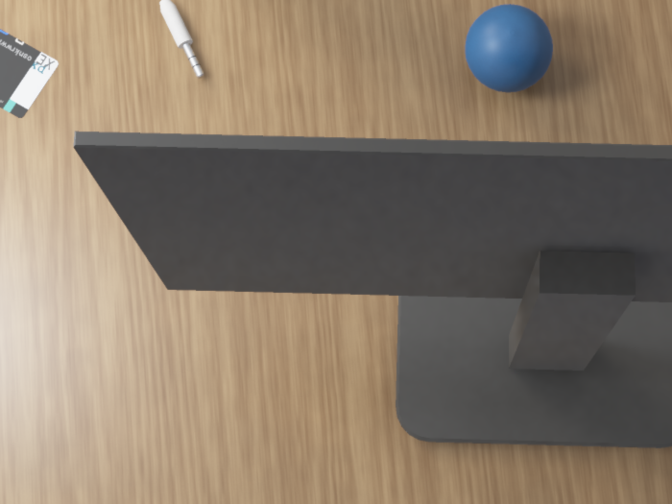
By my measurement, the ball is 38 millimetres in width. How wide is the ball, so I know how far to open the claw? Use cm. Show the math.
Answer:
Real size ≈ 3.8 cm (from the question)
There's nothing to calculate: the width is 3.8 cm.
